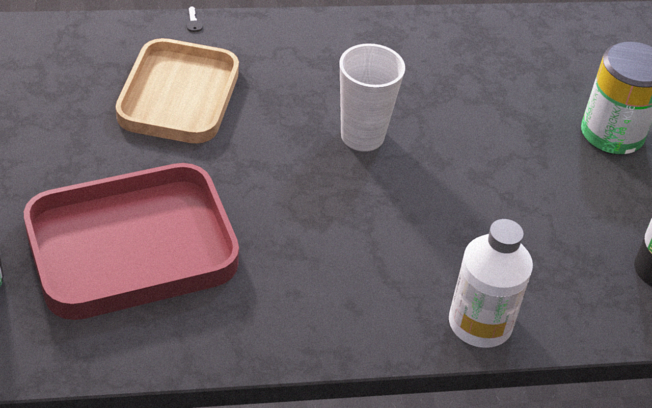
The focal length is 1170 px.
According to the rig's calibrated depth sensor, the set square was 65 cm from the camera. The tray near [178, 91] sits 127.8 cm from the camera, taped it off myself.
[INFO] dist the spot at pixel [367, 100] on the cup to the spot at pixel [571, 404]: 111.3 cm
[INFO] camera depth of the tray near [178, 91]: 127.8 cm
